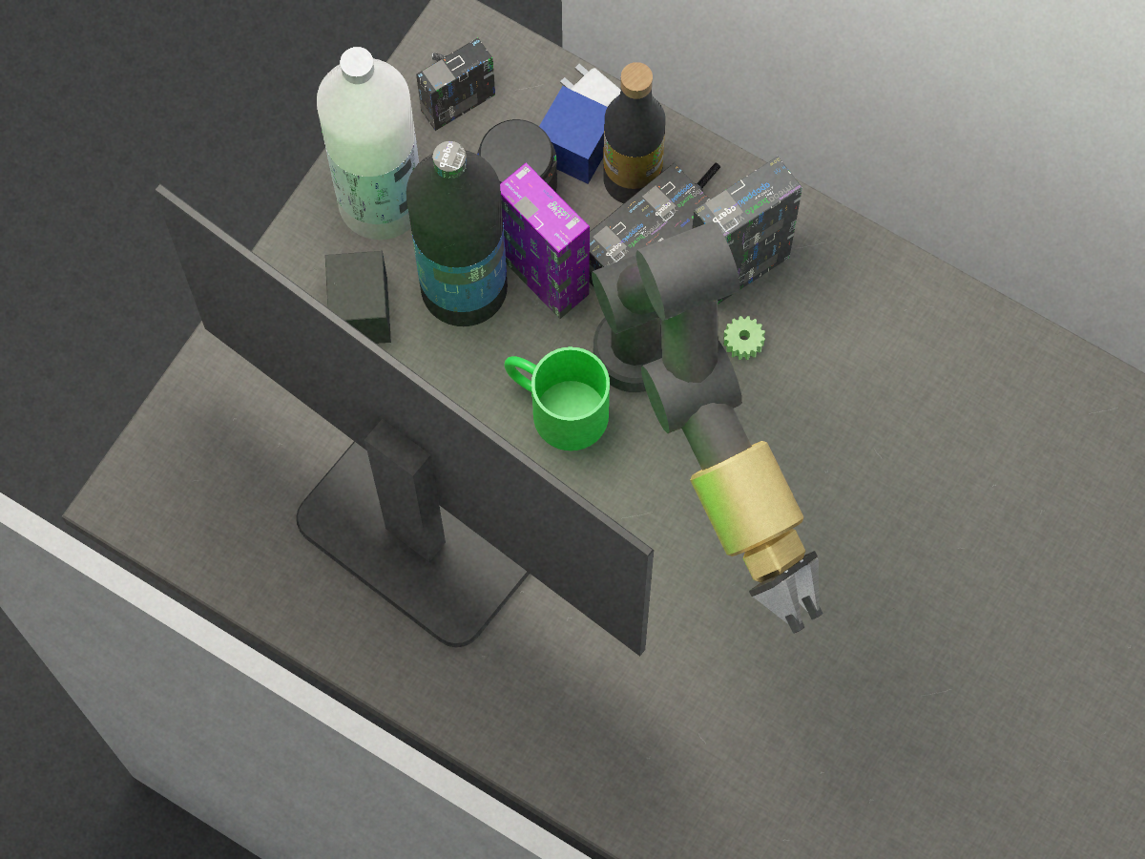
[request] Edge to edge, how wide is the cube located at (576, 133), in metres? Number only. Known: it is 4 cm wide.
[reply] 0.04
